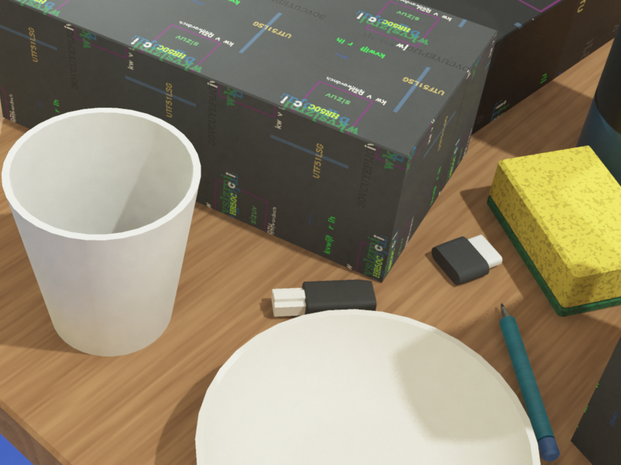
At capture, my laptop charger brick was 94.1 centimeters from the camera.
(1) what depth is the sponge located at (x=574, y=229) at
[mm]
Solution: 515 mm
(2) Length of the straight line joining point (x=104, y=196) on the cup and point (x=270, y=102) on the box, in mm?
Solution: 88 mm
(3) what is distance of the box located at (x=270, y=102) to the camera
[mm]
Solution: 480 mm
